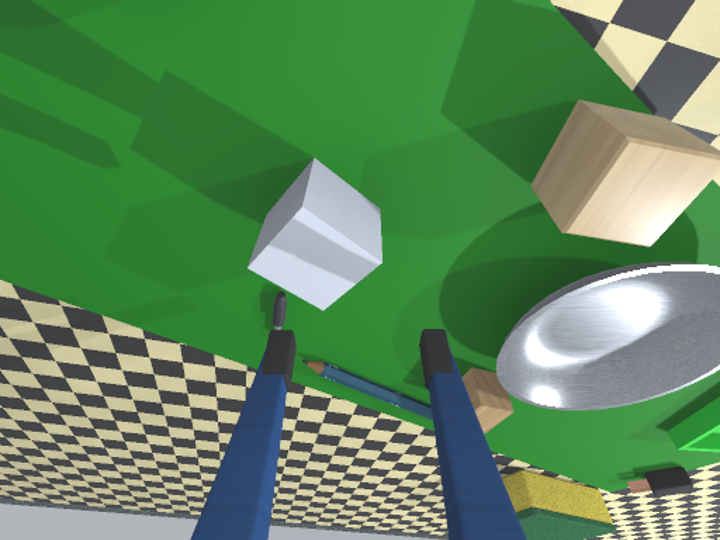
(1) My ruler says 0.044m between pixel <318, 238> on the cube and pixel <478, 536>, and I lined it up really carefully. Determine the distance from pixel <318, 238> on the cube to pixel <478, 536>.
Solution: 0.044m
